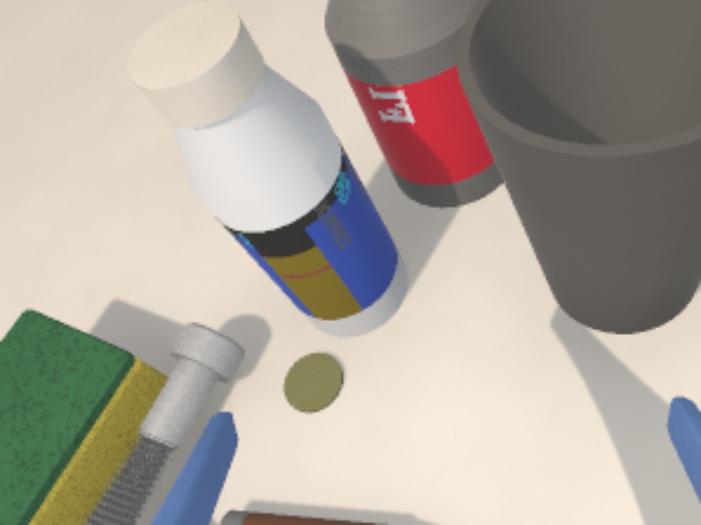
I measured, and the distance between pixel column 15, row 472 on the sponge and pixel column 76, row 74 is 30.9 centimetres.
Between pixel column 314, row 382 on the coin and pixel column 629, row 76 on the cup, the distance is 17.1 centimetres.
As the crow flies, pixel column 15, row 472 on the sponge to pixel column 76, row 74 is 30.9 centimetres.
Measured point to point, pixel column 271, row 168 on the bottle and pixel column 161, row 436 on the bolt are 12.8 centimetres apart.
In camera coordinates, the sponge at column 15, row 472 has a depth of 26.2 centimetres.
